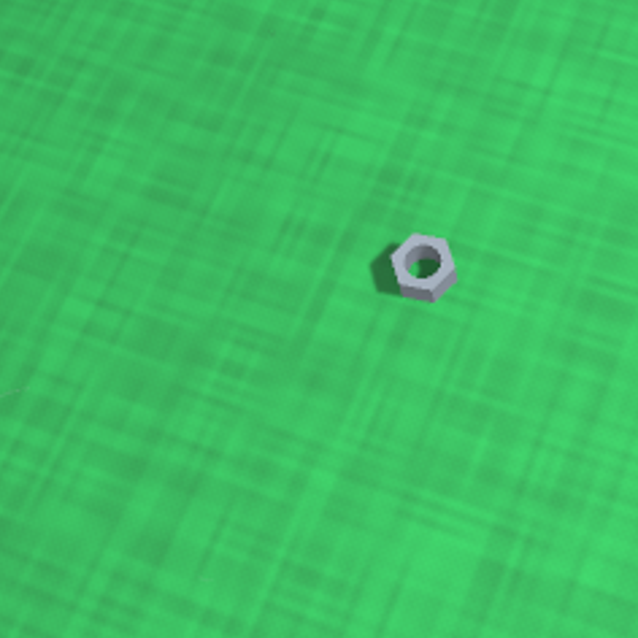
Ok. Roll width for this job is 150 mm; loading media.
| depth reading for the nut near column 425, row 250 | 366 mm |
